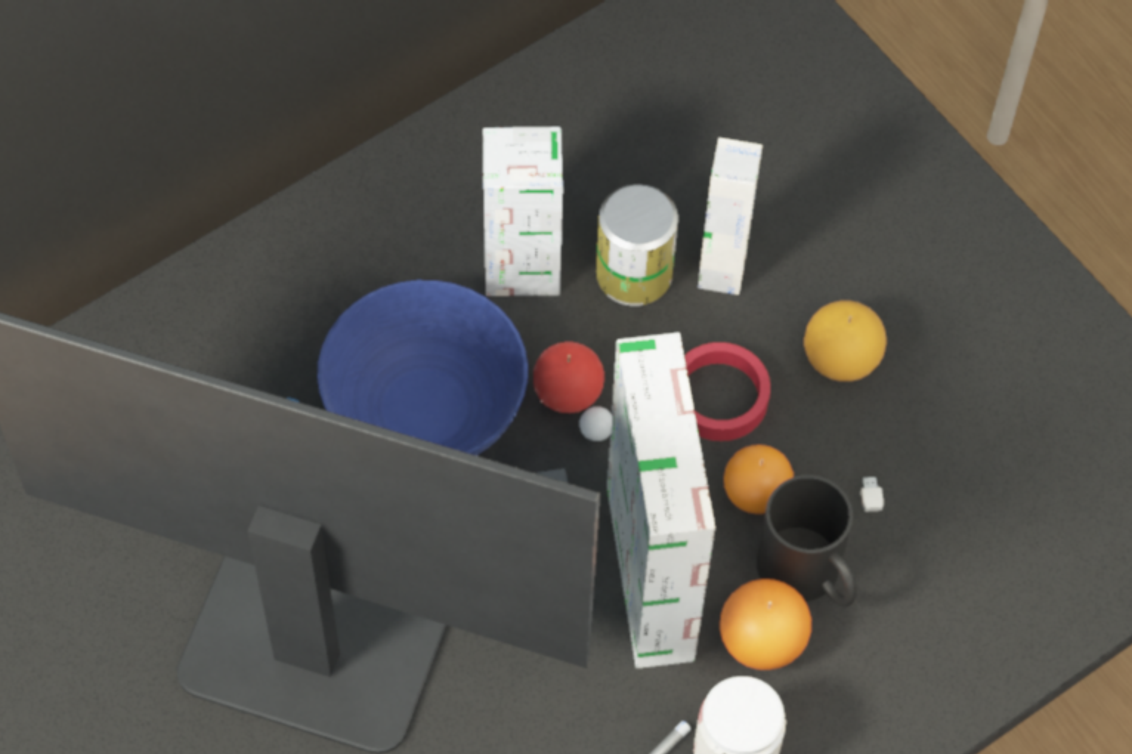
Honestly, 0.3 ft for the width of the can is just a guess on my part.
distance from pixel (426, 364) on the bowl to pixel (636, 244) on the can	0.8 ft.
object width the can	0.2 ft.
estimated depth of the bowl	8.4 ft.
